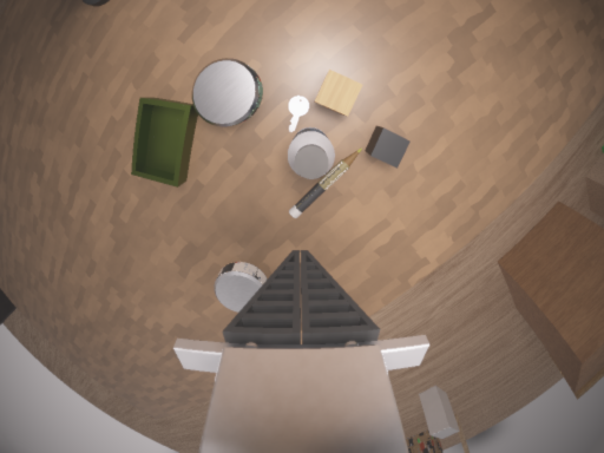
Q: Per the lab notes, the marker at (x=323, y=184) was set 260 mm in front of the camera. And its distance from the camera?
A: The camera sees the marker at (x=323, y=184) at a depth of 260 mm.
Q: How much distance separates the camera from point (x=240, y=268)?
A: Measured from the camera, point (x=240, y=268) is 298 mm away.
